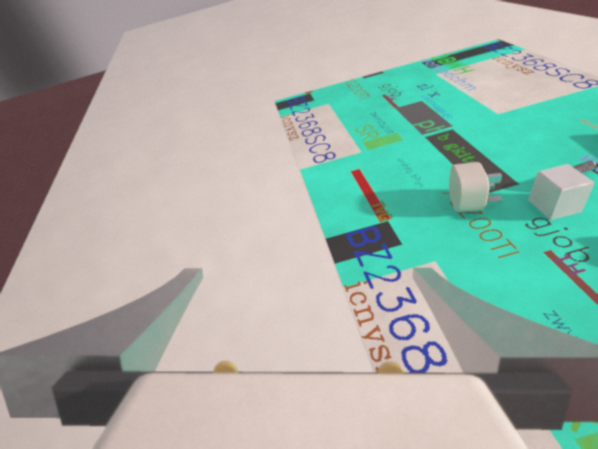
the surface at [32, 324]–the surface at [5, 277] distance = 63 inches
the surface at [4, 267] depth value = 63 inches
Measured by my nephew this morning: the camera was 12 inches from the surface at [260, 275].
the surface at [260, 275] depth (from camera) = 12 inches
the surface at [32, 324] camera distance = 12 inches
